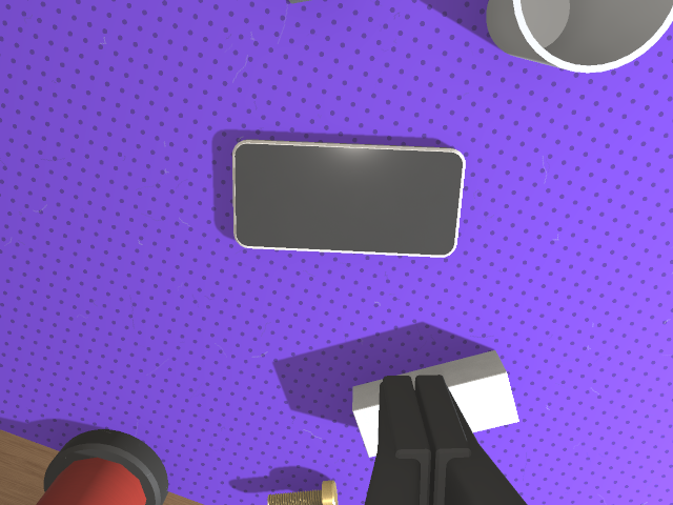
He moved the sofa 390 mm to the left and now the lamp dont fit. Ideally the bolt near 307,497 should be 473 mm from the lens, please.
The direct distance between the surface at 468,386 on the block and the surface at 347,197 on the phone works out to 147 mm.
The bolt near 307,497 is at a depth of 409 mm.
